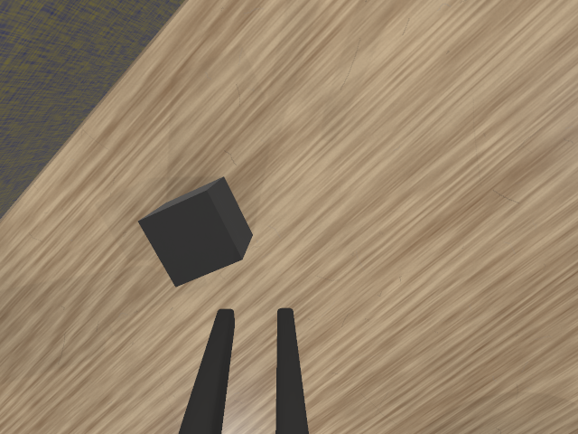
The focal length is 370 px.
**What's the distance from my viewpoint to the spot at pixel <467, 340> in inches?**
7.9 in

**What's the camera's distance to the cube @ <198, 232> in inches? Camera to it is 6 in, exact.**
6 in

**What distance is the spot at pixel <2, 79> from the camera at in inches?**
16 in

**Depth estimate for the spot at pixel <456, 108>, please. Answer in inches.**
6.5 in

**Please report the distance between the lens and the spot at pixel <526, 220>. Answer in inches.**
7 in

